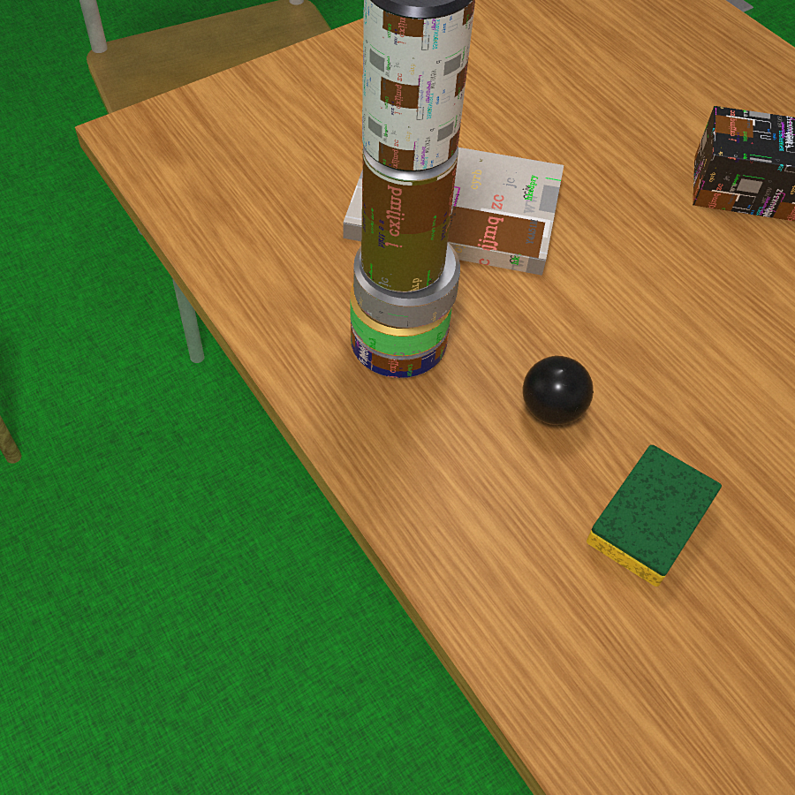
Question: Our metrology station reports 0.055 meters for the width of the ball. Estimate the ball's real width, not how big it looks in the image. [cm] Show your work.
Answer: Physical size ~ 5.5 cm (given)
No estimate is needed, so the answer is 5.5 cm.
